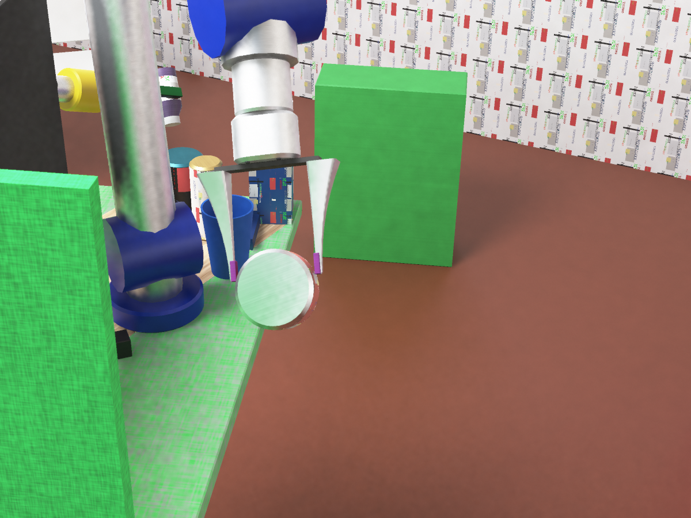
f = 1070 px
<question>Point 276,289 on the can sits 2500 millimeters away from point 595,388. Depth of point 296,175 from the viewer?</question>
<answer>5005 millimeters</answer>
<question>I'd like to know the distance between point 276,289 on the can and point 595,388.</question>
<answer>2500 millimeters</answer>
